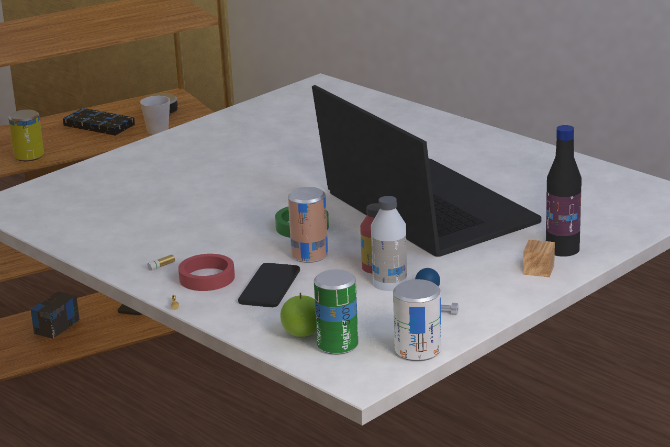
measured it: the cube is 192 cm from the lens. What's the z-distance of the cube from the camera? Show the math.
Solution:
Depth = 192.0 cm (as stated)
There's nothing to calculate: the depth is 192.0 cm.
